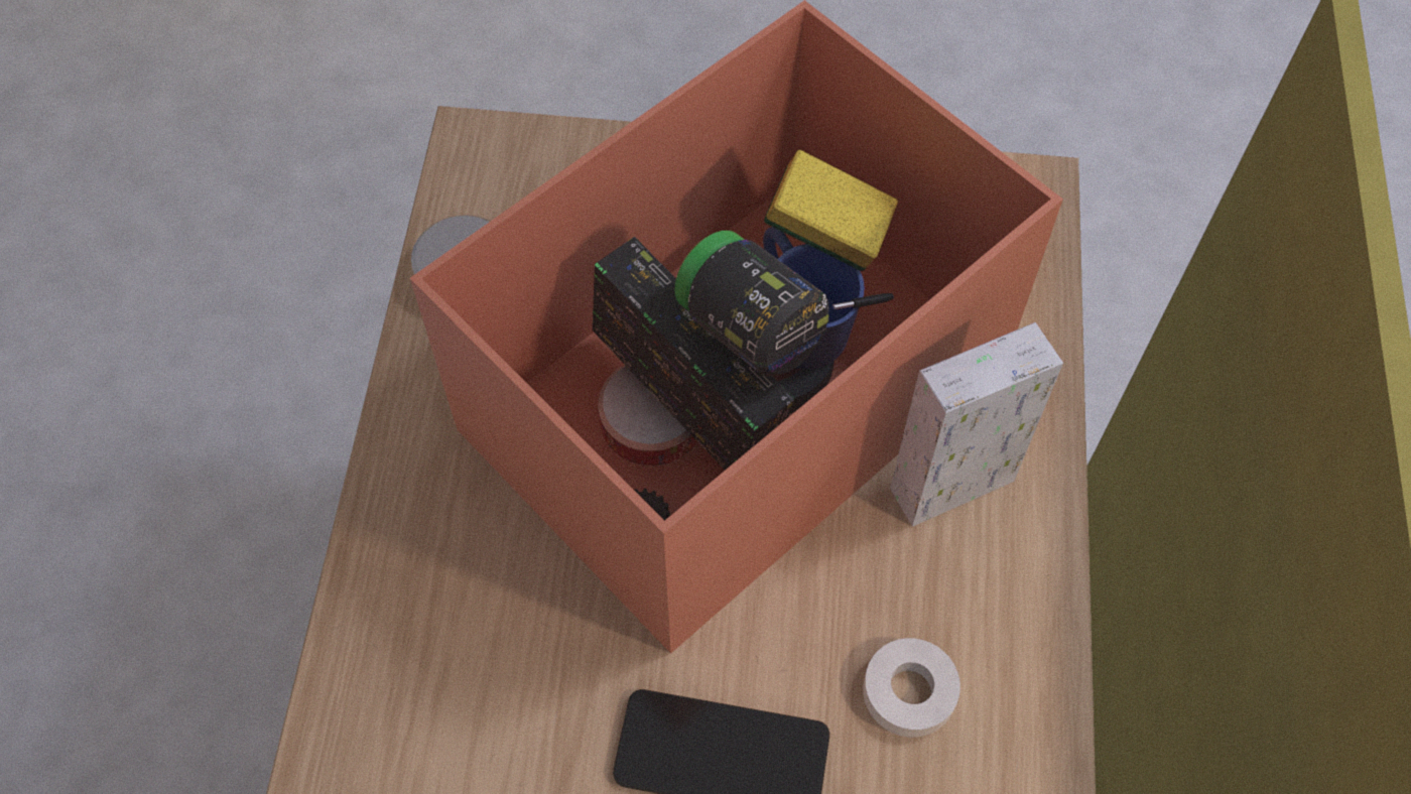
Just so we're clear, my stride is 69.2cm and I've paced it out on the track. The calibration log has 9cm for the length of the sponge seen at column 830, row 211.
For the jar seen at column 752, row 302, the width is 6.9cm.
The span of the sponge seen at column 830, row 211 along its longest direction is 9cm.
